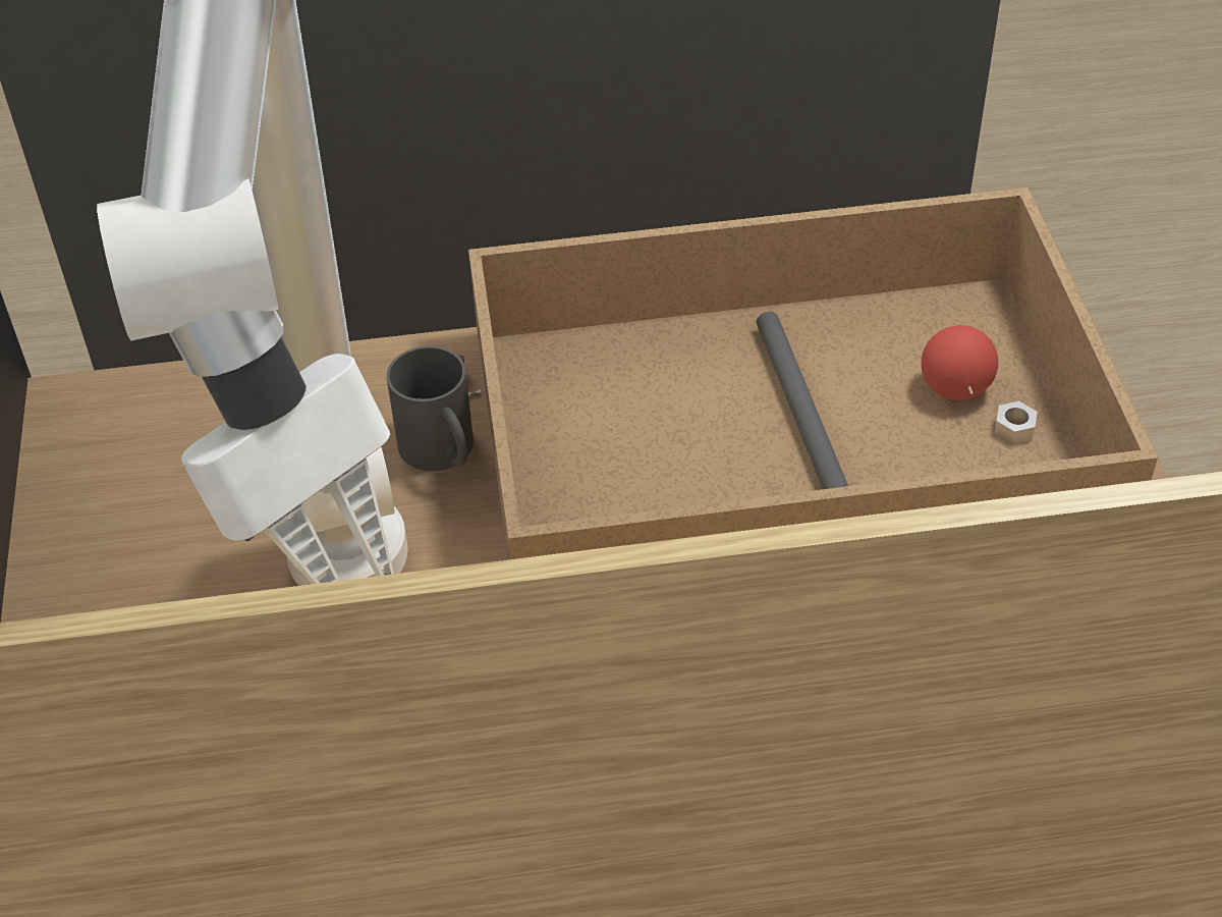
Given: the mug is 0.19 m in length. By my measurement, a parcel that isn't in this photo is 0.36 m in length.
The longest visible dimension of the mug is 0.19 m.
